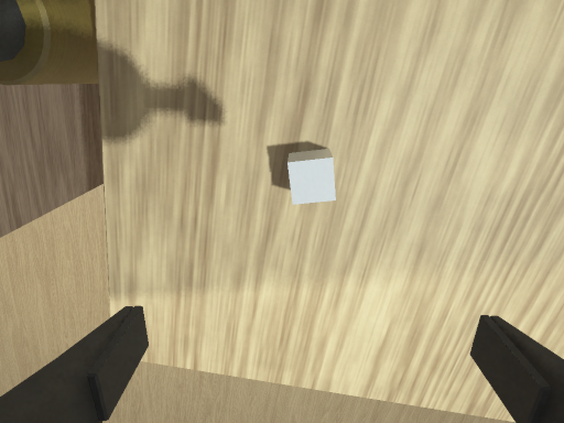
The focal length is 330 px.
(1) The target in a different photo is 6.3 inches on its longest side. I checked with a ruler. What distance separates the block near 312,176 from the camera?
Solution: 10.2 inches
